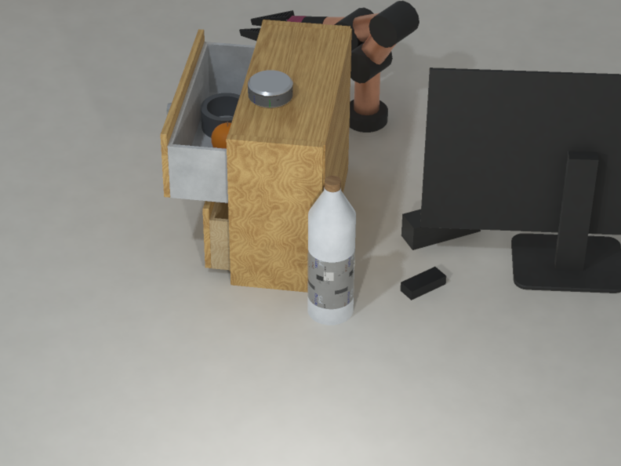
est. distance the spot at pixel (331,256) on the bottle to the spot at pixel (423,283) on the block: 25 cm
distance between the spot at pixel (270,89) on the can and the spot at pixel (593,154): 62 cm
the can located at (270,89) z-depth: 315 cm
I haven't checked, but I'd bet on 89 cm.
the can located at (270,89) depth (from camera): 315 cm
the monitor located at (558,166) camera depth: 321 cm
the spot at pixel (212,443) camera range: 296 cm
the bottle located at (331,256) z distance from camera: 311 cm
